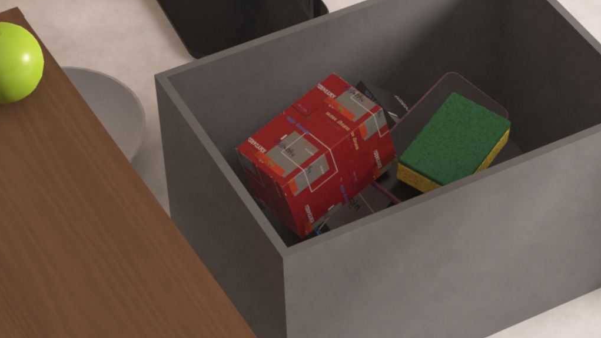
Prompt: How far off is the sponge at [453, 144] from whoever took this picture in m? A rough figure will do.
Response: 1.6

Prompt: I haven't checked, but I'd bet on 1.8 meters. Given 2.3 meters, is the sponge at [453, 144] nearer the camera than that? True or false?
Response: True.

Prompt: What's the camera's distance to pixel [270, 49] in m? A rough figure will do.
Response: 1.6

